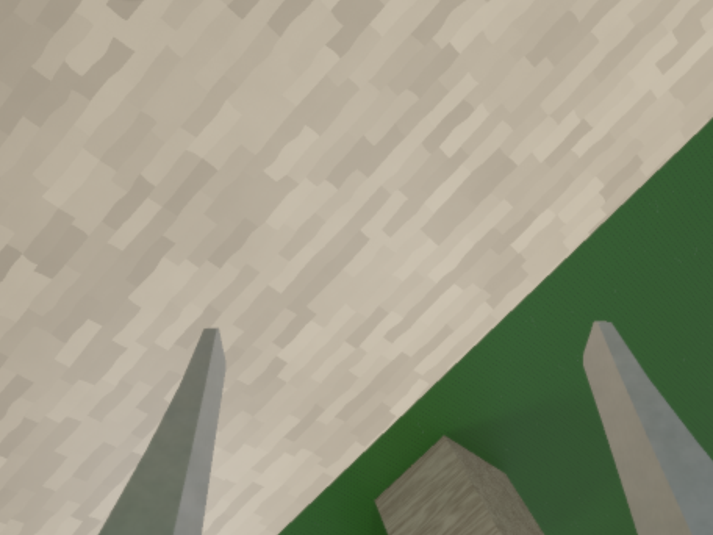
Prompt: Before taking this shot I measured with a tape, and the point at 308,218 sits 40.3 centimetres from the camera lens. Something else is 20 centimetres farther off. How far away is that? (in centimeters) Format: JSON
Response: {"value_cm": 60.3}

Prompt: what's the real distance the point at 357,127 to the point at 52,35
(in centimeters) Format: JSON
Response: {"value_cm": 16.5}

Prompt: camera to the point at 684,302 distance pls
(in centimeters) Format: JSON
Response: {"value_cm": 155.1}

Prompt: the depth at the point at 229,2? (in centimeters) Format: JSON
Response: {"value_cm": 32.9}

